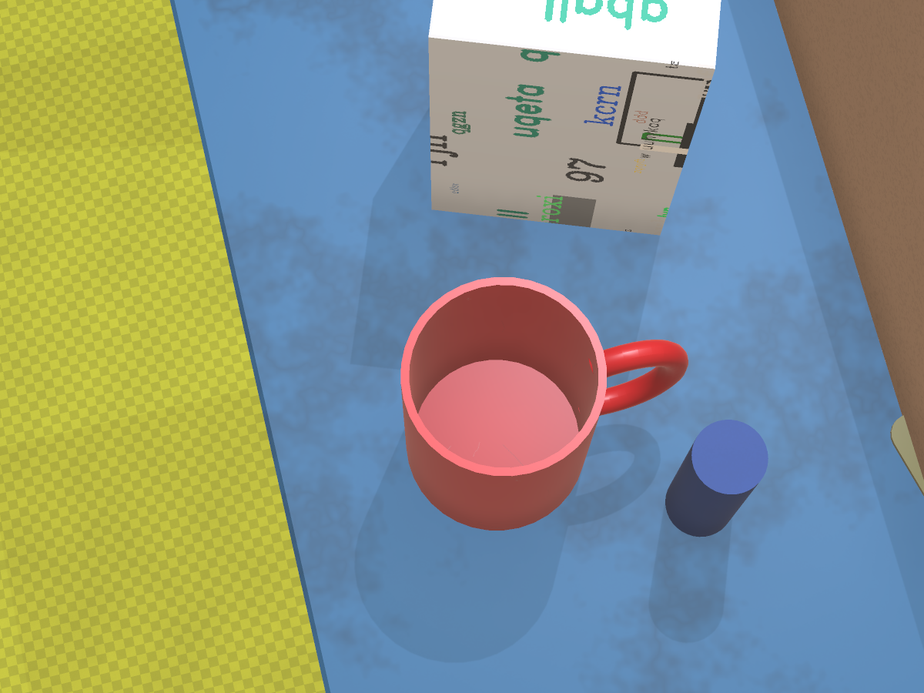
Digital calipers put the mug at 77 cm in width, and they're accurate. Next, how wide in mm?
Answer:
77 cm can't be right. It looks like about 77 mm.
